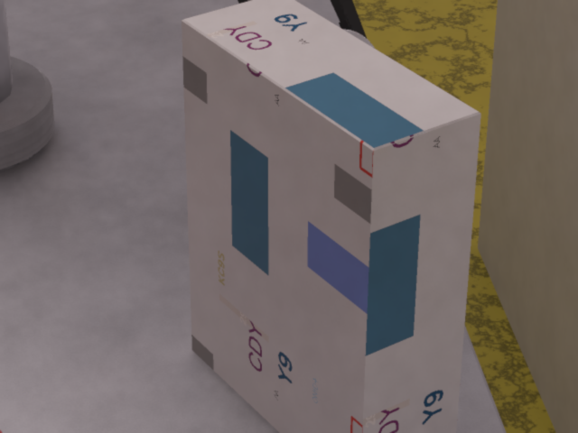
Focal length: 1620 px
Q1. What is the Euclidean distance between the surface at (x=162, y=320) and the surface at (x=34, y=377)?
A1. Roughly 85 millimetres in a straight line.

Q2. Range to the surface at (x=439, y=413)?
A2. Its depth is about 798 millimetres.

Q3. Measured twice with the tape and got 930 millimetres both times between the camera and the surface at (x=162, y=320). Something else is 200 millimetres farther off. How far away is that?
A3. That would be 1130 millimetres.

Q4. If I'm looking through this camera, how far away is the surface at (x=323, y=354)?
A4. That's 779 millimetres.

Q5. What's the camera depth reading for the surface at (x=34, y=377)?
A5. 884 millimetres.

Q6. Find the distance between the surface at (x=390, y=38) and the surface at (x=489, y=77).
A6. It comes to 208 millimetres.

